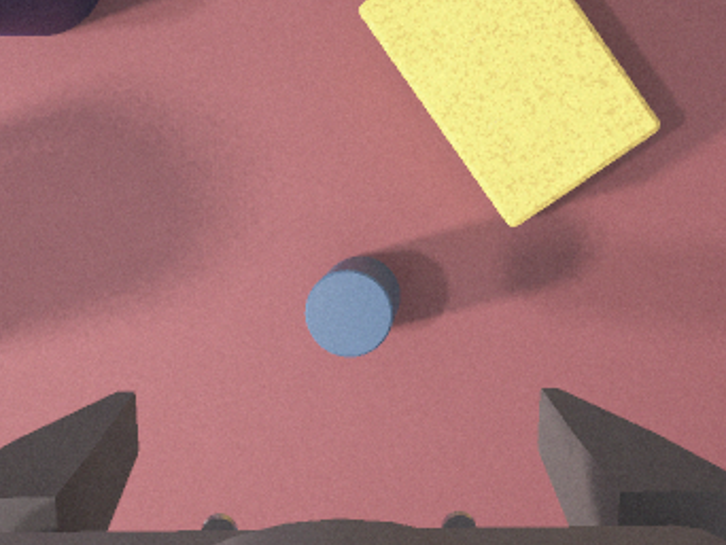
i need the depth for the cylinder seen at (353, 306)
Approximately 301 mm

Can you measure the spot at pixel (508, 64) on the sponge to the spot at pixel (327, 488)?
Approximately 182 mm

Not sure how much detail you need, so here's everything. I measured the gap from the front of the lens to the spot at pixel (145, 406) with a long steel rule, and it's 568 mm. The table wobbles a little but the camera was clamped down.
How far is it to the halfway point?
284 mm

